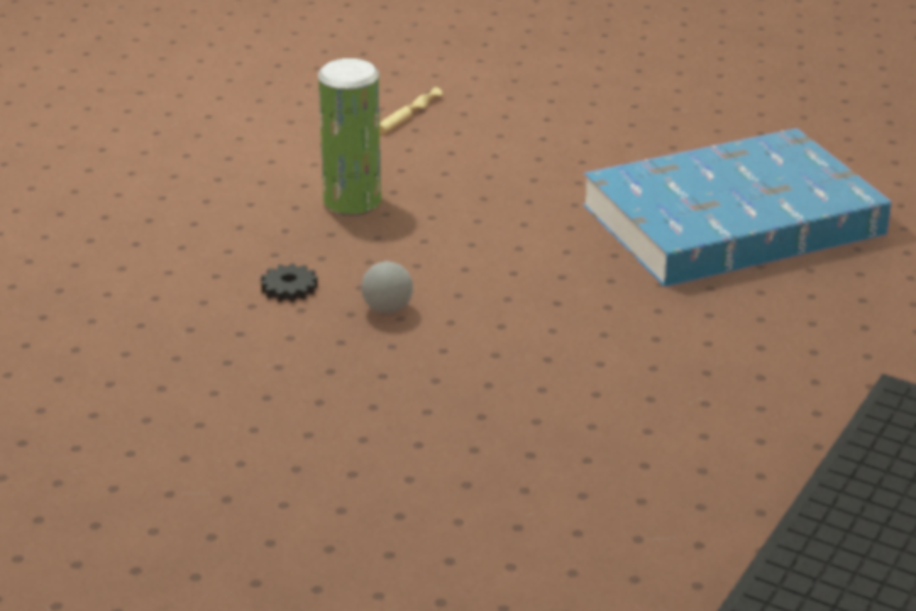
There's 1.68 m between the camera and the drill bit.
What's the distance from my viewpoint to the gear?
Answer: 1.43 m
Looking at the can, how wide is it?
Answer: 0.05 m
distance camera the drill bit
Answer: 1.68 m
